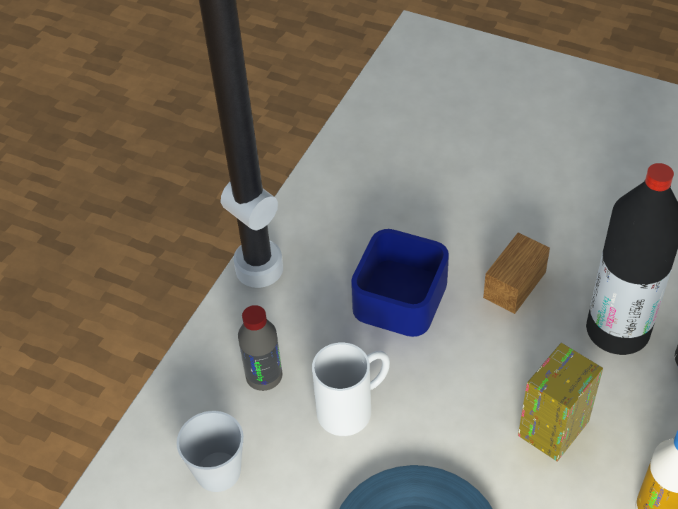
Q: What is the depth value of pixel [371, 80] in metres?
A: 1.85 meters.
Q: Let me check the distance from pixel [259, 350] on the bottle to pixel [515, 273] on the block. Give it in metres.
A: 0.37 meters.
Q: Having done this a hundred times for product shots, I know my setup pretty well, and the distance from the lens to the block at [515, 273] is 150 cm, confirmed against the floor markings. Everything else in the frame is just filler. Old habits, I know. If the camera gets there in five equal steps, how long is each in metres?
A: 0.3 meters.
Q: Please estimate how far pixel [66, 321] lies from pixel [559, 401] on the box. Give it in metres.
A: 1.41 meters.
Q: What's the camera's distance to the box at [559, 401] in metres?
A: 1.29 meters.
